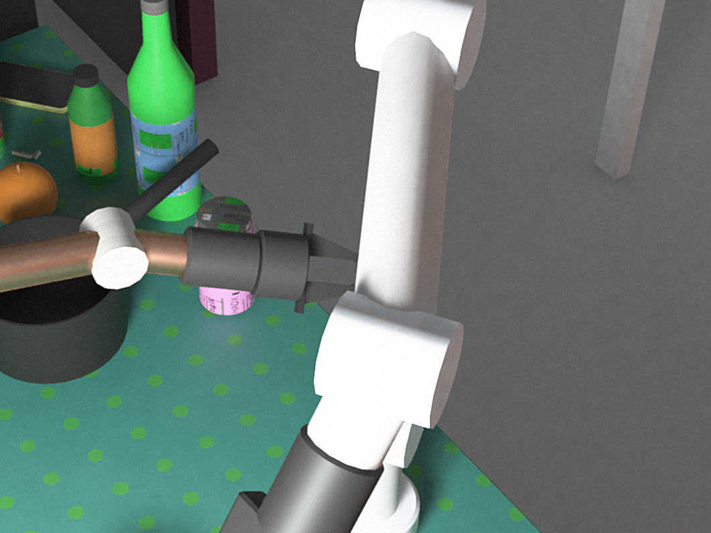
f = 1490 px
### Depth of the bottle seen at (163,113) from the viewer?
168 centimetres

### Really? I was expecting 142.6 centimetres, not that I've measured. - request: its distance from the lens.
168 centimetres

